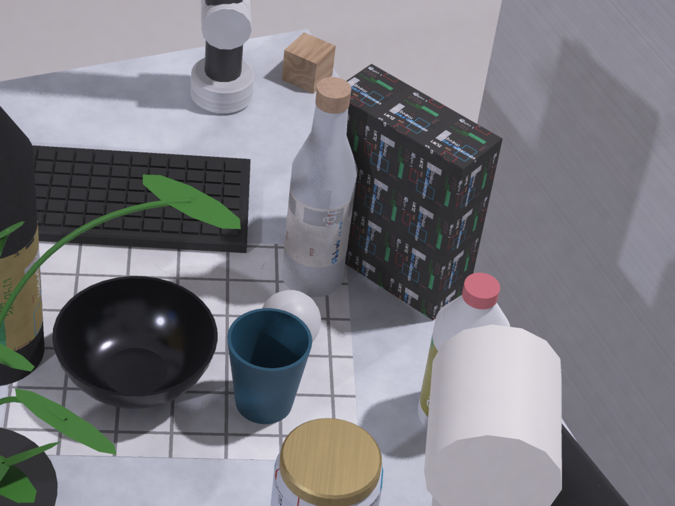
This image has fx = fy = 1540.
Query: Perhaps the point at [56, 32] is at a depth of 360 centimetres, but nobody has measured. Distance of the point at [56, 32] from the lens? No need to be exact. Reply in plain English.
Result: Along the camera's viewing axis, the point at [56, 32] is 279 centimetres out.
